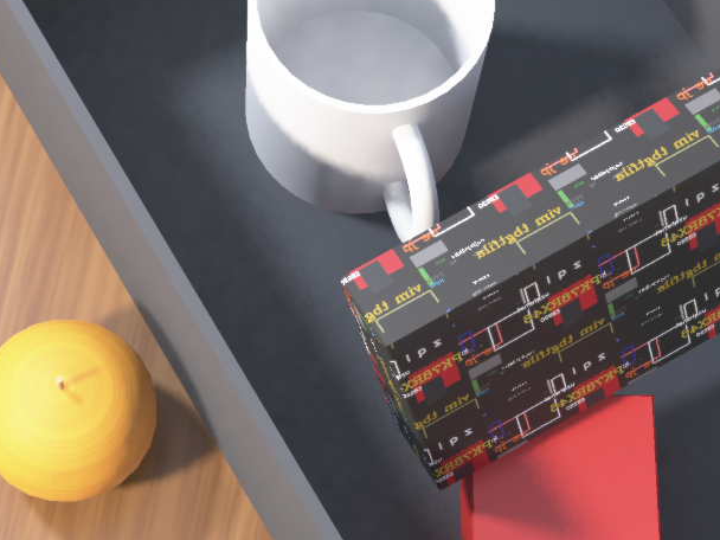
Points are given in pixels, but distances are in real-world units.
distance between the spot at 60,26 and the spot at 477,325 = 26.1 centimeters.
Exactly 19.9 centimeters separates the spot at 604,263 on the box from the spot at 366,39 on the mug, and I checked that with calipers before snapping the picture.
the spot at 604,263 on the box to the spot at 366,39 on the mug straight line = 19.9 centimeters.
